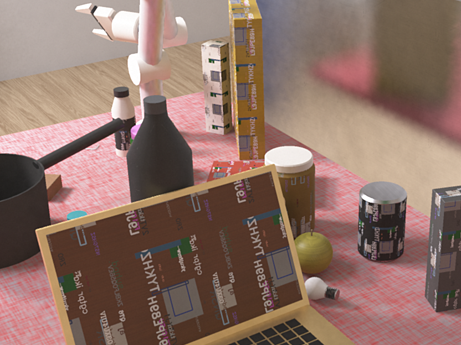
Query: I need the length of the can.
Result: About 0.13 meters, I think.
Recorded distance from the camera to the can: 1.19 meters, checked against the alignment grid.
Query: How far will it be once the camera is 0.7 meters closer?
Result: That comes to 0.49 meters.
